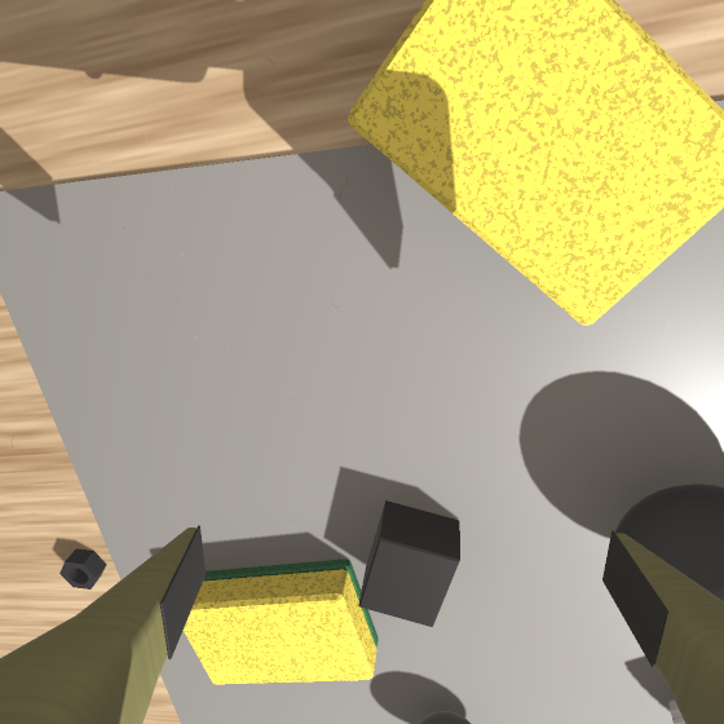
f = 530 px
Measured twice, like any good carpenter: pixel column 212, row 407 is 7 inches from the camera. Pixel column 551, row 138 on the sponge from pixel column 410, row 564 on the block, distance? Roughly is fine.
5 inches
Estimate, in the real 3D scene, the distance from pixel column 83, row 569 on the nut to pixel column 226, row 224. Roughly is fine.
6 inches
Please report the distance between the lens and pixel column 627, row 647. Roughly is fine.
8 inches
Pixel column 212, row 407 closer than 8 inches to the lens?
yes
